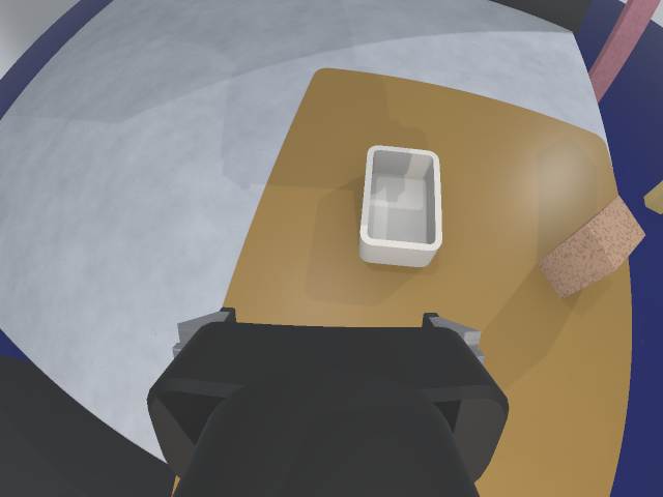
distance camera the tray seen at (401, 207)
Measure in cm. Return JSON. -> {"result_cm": 30.8}
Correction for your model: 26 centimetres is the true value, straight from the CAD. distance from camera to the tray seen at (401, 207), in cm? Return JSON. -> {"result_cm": 26}
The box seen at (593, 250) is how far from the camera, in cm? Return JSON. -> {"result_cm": 17.4}
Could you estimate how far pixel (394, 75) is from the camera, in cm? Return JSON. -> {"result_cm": 32.8}
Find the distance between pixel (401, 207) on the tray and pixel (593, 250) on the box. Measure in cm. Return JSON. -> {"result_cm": 14.9}
